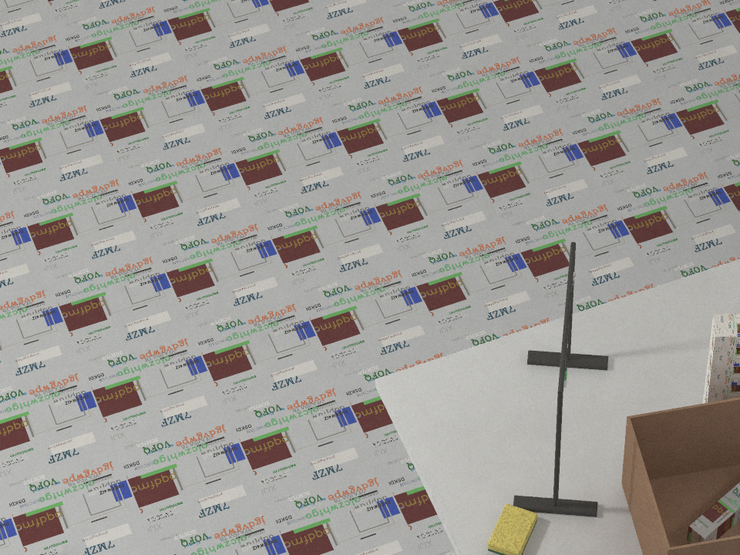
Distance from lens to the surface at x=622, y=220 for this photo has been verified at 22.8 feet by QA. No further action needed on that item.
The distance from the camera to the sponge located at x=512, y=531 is 17 feet.
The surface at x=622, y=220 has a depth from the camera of 22.8 feet.
